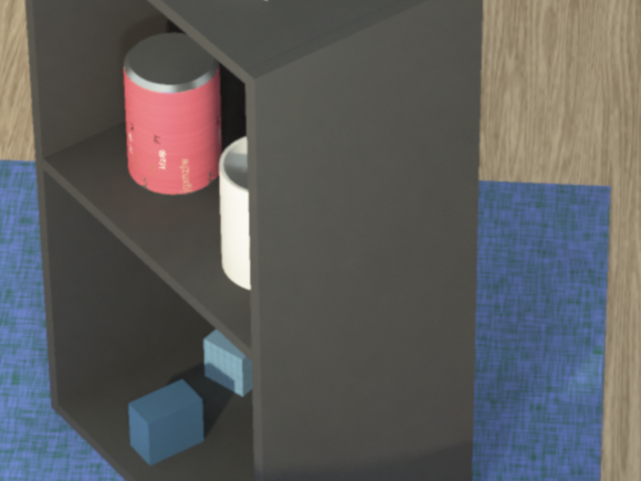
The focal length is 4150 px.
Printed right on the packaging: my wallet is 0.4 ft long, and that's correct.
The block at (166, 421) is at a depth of 11.1 ft.
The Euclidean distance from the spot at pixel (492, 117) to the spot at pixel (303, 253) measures 6.4 ft.
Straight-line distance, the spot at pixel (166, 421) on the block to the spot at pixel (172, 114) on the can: 1 ft.
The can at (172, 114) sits 10.5 ft from the camera.
